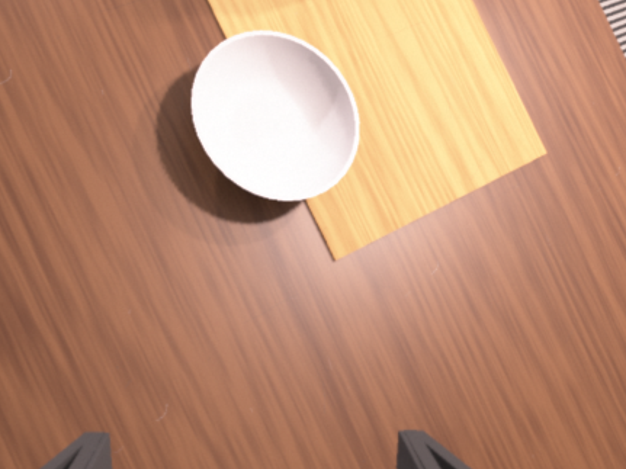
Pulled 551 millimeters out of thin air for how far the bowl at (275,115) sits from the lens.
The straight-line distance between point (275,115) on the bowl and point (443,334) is 234 millimeters.
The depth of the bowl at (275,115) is 438 millimeters.
